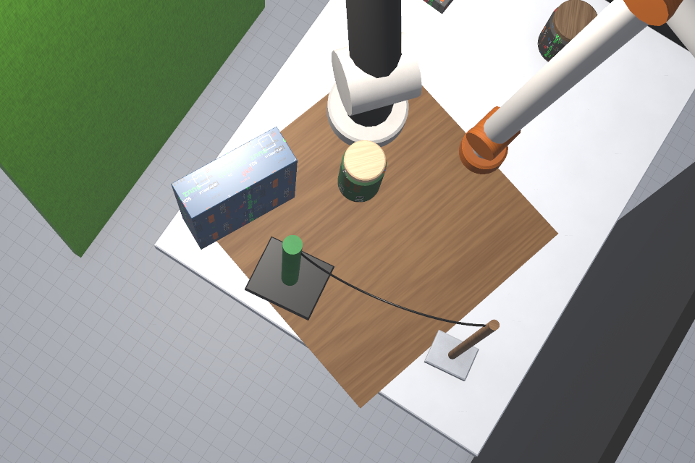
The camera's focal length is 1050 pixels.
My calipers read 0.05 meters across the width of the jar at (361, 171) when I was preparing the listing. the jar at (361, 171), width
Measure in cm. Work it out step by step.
Actual size = 5.0 cm (given)
Answer: 5.0 cm
